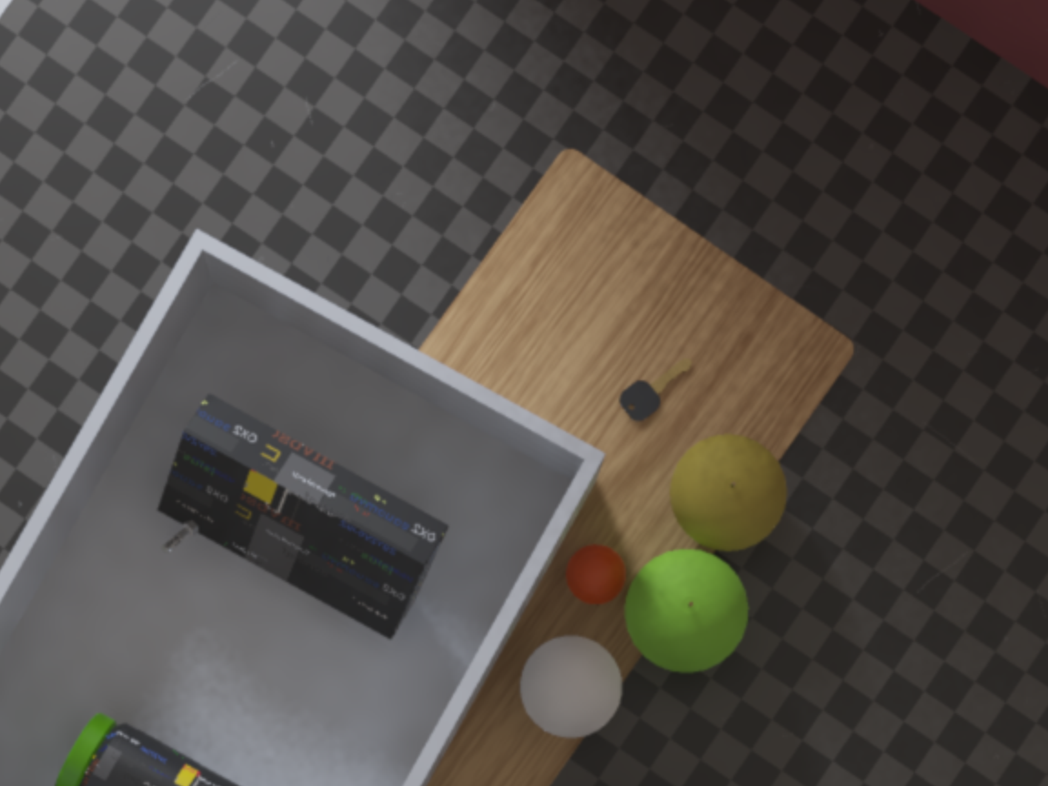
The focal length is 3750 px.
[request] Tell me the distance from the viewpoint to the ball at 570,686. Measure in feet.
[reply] 8ft.
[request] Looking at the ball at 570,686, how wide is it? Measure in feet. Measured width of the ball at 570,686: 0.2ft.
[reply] 0.2ft.
